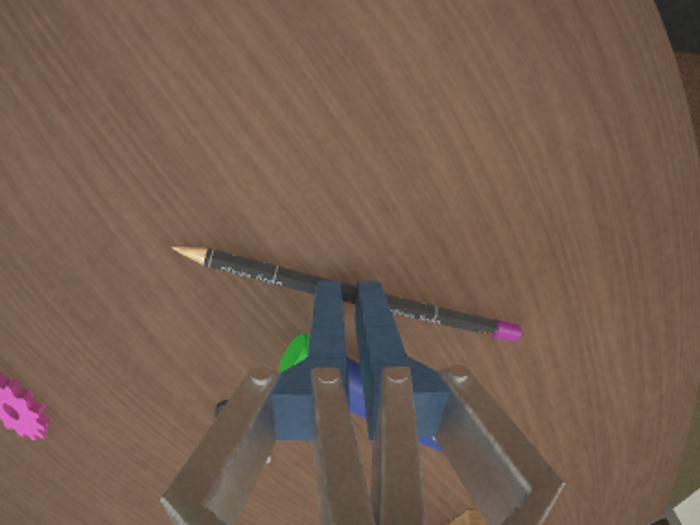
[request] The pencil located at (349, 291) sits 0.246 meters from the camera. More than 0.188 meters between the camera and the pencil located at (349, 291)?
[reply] yes
